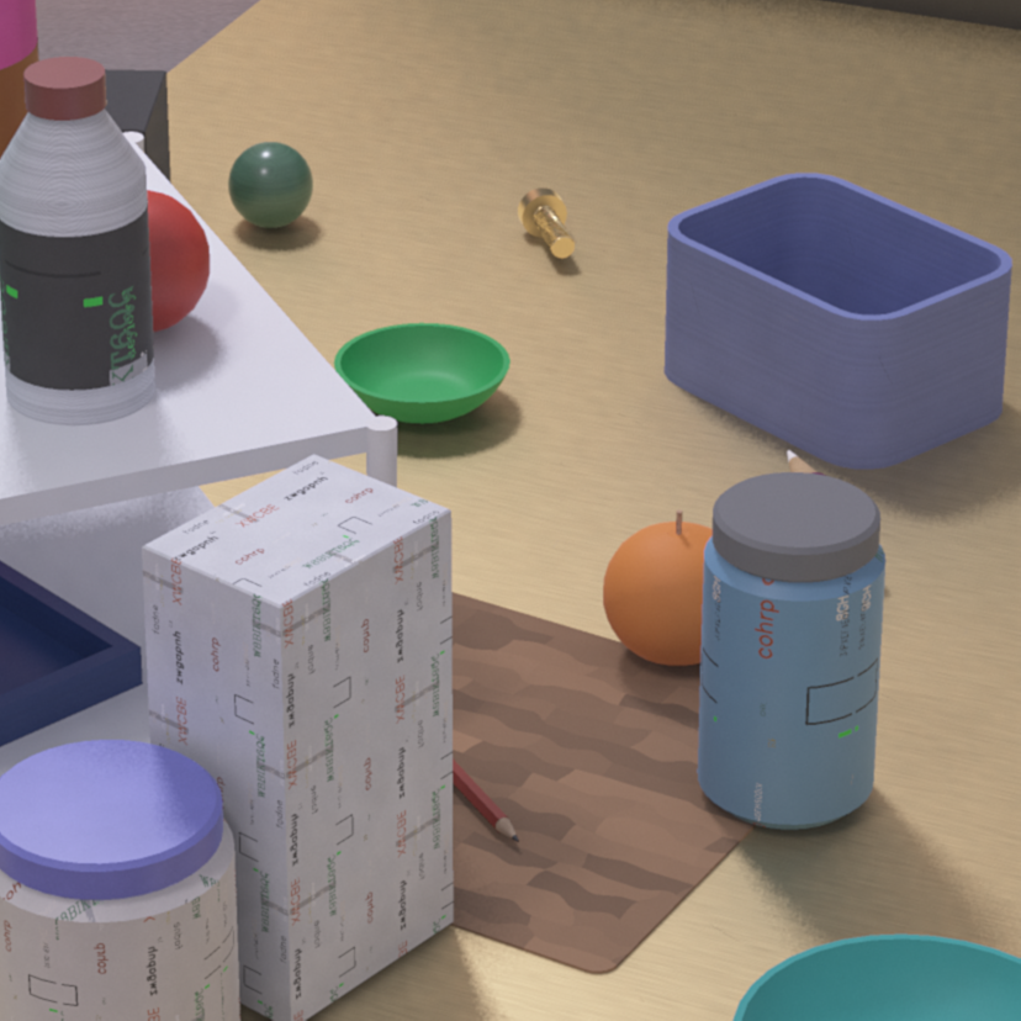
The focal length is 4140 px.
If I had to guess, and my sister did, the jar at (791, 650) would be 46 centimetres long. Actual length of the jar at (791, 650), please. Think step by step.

Distance from the camera ≈ 156.3 cm
Endpoints: (781, 827), (799, 472)
Size in pixels = sqrt((799 - 781)^2 + (827 - 472)^2) = 355 px
Physical size = distance from the camera * size in pixels / focal length = 156.3 * 355 / 4140 = 13.4 cm
